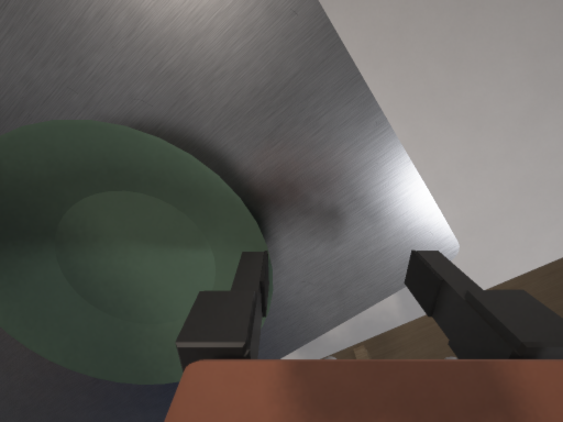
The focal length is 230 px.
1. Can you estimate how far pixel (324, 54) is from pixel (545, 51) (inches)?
Roughly 4.8 inches.
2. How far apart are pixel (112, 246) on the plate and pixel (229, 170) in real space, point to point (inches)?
Close to 3.8 inches.
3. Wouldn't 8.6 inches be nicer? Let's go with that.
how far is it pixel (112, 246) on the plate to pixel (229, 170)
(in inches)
roughly 3.8 inches
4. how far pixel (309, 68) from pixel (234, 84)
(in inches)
It's about 1.6 inches.
